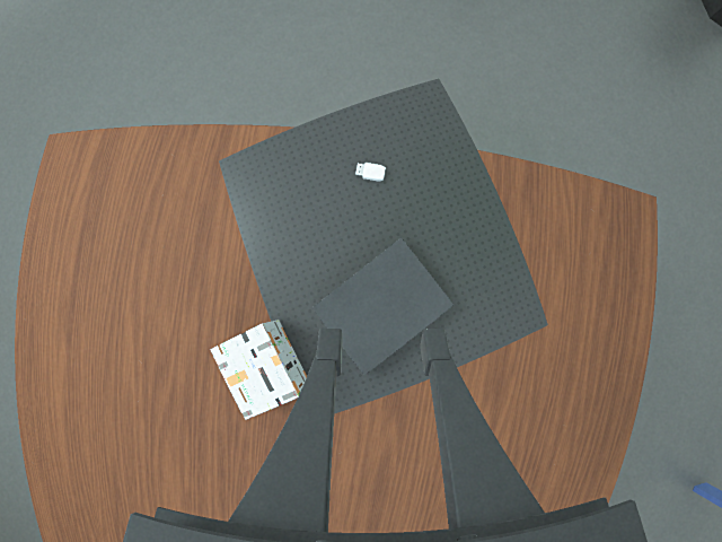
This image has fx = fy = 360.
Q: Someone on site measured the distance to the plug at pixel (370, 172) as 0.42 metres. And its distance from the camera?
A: That's given as 0.42 metres.
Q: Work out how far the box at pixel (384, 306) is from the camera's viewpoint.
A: Depth: 0.4 metres.
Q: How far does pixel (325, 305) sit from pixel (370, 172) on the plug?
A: I get 0.17 metres.
